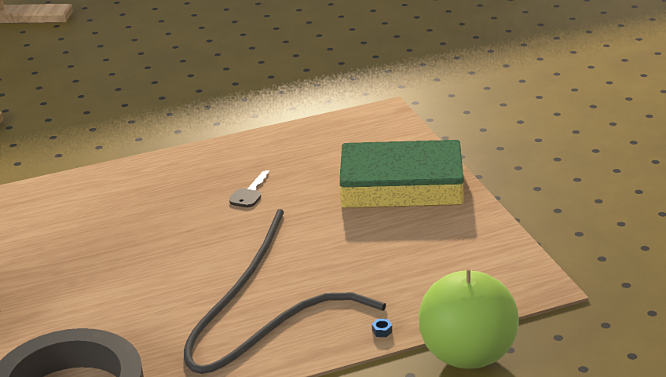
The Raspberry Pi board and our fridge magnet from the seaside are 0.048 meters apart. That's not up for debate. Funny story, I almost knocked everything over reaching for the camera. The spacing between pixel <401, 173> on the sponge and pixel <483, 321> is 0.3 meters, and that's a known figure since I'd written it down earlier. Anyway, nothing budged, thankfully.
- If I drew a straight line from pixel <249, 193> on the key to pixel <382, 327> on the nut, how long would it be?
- 0.274 meters
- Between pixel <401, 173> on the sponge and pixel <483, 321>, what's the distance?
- 0.3 meters
